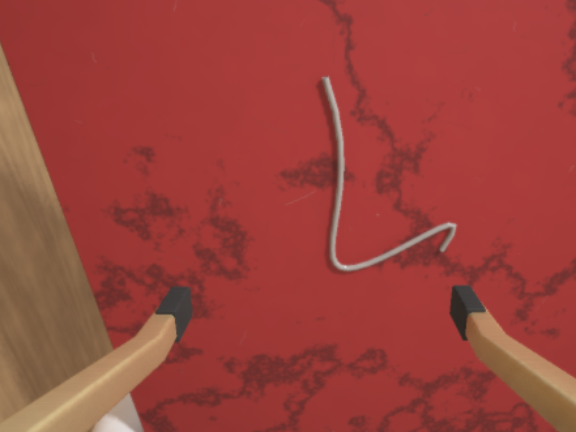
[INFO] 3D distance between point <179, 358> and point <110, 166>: 21.4 cm
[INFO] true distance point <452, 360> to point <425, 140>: 26.7 cm
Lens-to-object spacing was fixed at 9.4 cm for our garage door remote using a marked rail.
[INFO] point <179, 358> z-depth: 49.9 cm
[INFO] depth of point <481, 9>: 34.8 cm
